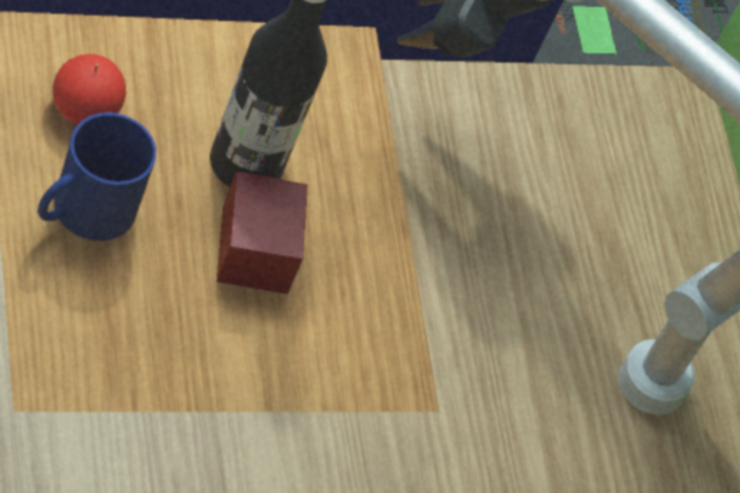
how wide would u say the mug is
0.08 m
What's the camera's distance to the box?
2.8 m
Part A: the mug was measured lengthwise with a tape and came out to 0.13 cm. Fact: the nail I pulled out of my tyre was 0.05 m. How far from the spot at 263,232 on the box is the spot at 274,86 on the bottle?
0.14 m
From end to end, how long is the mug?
Roughly 0.13 m. The 0.13 cm figure must have the wrong number or unit.
